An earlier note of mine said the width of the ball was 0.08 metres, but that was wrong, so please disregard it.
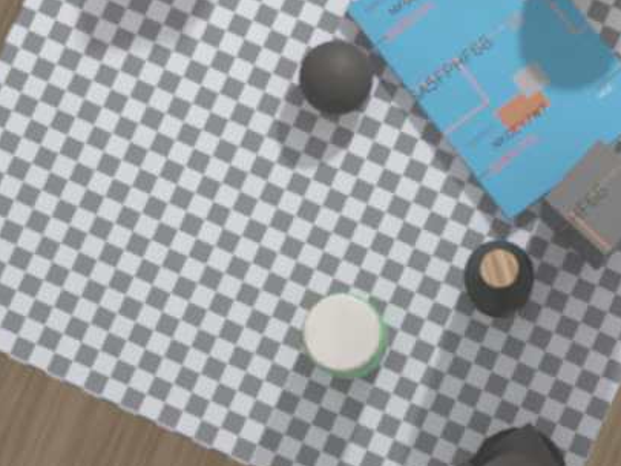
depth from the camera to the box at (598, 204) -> 2.29 metres
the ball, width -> 0.06 metres
